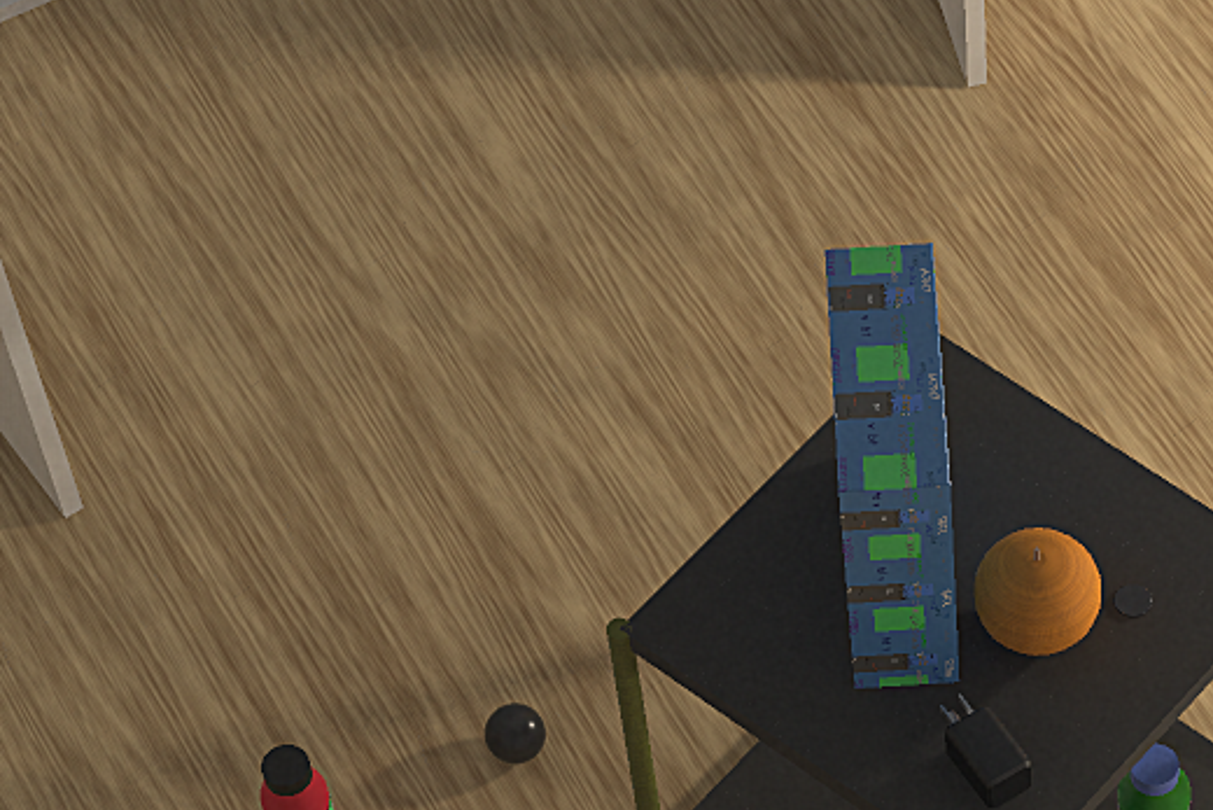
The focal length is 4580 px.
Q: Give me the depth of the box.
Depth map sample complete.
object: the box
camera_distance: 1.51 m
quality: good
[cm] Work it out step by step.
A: Depth = 151.0 cm (as stated)
There's nothing to calculate: the depth is 151.0 cm.
